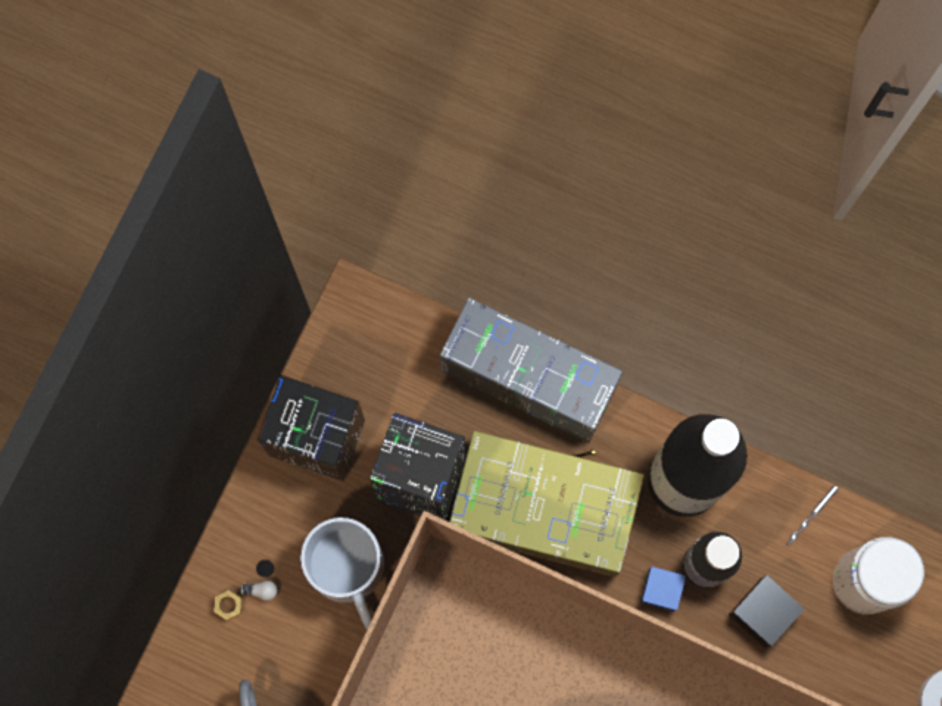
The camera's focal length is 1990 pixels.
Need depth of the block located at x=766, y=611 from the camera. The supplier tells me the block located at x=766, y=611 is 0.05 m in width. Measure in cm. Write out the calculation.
Actual size = 5.0 cm (your figure)
Endpoints: (747, 595), (785, 629)
Size in the image = √((785 − 747)² + (629 − 595)²) = 51 px
Depth = focal length × actual size / size in the image = 1990 × 5.0 / 51 = 195.1 cm
